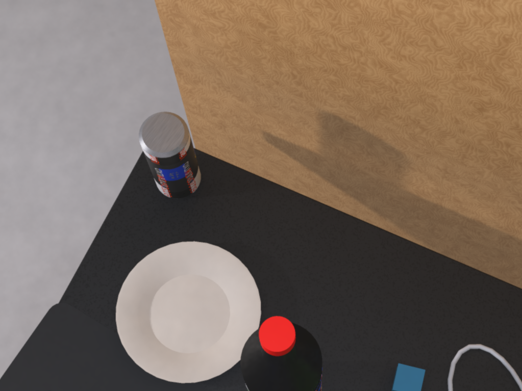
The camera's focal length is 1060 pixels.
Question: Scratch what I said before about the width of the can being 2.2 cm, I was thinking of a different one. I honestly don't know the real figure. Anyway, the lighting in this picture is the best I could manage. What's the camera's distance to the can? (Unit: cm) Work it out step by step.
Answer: Physical size ≈ 5.1 cm
Opposite edges: (148, 162), (193, 147)
Size in pixels = √((193 − 148)² + (162 − 147)²) = 47 px
Depth = focal length × physical size ÷ size in pixels = 1060 × 5.1 ÷ 47 = 115.0 cm
